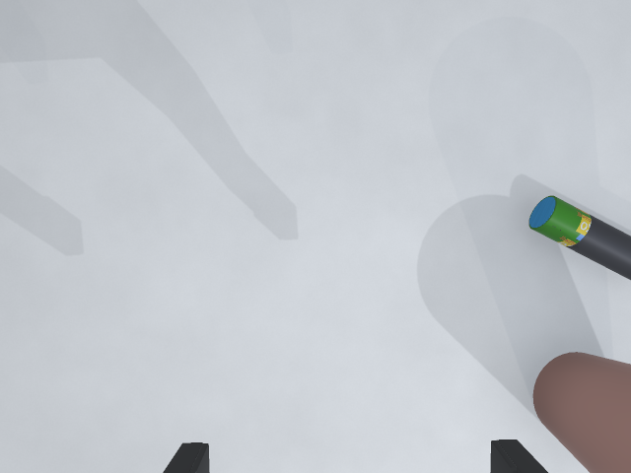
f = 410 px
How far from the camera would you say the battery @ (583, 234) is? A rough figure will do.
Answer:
About 22cm
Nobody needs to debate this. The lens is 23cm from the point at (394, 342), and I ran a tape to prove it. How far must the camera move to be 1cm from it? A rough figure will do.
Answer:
22cm
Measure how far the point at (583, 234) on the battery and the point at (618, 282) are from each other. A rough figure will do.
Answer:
About 5cm
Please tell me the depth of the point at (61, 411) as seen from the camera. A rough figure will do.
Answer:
About 22cm
